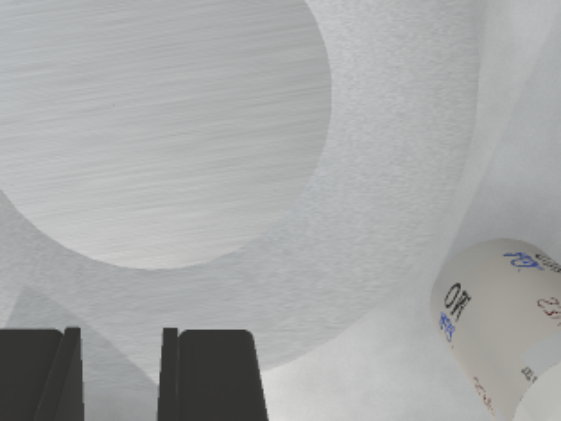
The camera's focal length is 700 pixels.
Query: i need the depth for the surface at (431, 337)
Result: ~35.3 cm
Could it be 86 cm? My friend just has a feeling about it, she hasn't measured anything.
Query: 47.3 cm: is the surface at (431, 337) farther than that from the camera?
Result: No
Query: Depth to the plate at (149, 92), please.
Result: ~28.7 cm
